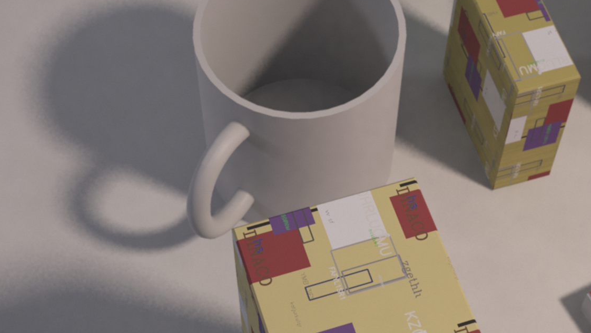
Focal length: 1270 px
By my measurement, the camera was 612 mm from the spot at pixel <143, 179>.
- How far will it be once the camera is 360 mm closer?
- 252 mm
